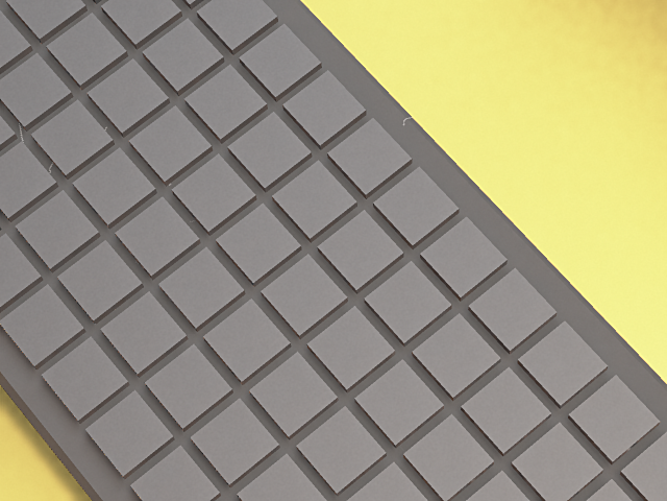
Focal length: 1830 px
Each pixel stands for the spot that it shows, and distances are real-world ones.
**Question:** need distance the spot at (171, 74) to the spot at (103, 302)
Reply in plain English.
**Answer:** Approximately 67 millimeters.

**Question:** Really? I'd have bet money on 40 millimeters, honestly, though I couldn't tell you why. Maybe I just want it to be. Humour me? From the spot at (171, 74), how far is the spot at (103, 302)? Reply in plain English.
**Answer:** I'd say 67 millimeters.

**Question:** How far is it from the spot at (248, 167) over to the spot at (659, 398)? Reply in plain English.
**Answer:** I'd say 123 millimeters.

